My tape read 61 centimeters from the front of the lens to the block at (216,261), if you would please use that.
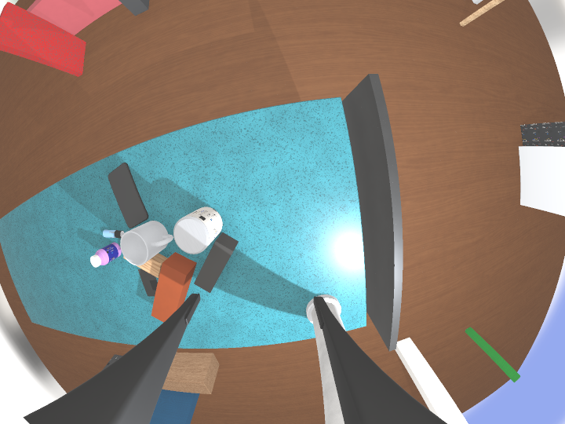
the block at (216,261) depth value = 61 centimeters.
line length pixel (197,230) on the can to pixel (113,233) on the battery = 42.1 centimeters.
